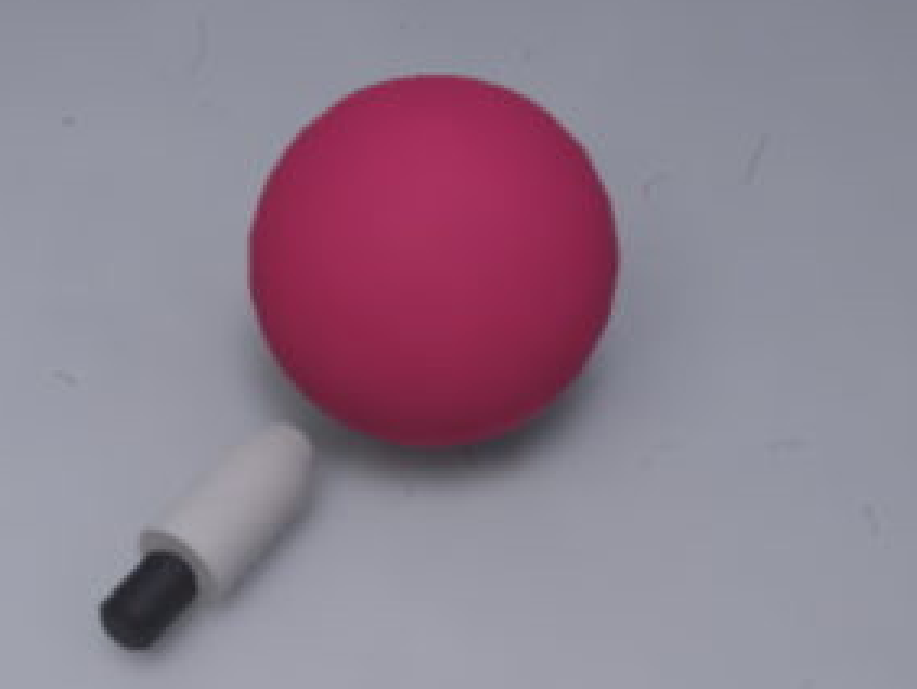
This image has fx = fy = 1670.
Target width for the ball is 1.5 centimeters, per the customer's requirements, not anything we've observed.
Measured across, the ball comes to 5.4 centimeters.
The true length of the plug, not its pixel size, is 4.3 centimeters.
